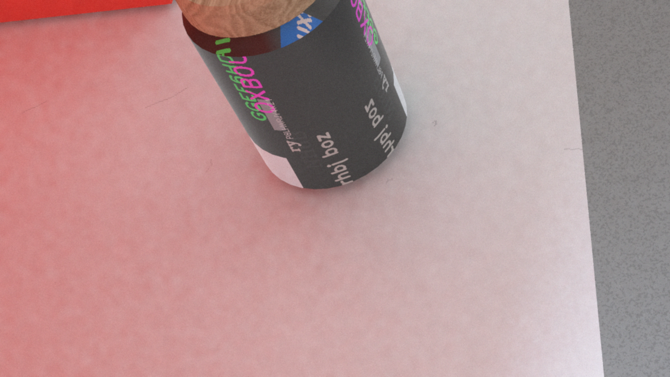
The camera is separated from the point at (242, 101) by 0.38 m.
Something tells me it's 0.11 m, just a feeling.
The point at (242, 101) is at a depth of 0.38 m.
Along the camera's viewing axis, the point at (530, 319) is 0.37 m out.
